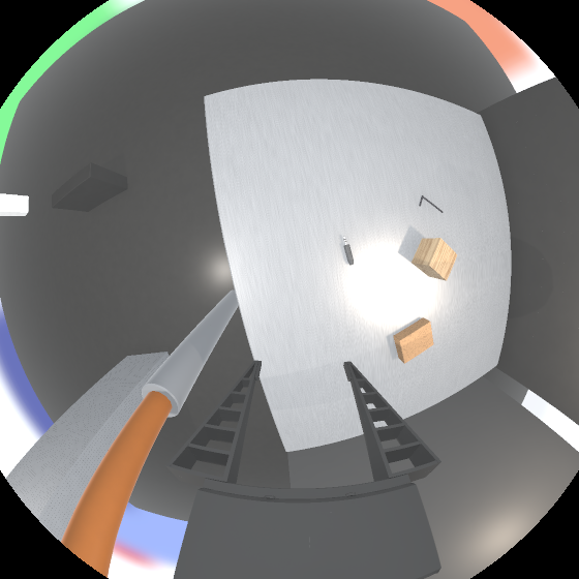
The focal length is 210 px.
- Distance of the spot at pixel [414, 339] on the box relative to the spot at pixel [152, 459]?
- 2861 mm
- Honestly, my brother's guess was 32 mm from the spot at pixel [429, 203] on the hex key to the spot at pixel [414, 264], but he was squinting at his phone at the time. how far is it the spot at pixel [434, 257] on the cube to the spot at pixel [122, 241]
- 1602 mm
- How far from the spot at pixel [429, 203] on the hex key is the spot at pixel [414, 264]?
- 121 mm
